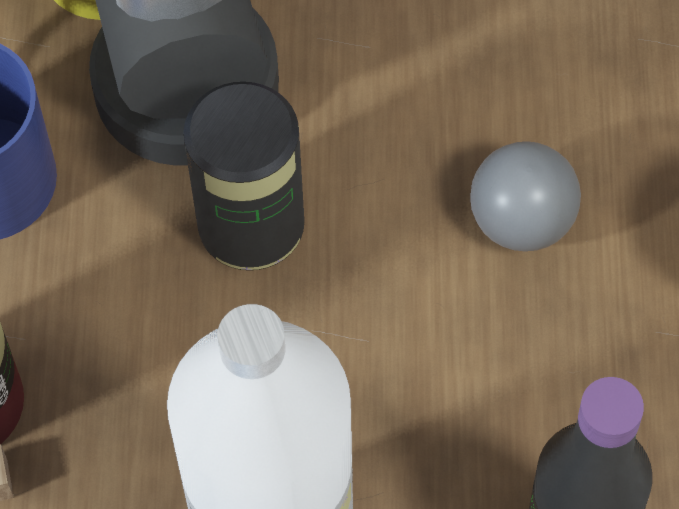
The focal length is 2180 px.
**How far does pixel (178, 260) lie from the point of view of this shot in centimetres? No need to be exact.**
~134 centimetres

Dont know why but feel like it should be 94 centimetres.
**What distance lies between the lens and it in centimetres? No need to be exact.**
~134 centimetres

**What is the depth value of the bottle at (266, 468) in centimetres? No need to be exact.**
~102 centimetres

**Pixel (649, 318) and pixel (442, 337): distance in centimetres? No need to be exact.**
~13 centimetres

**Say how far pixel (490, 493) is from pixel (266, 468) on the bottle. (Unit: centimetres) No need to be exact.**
~28 centimetres

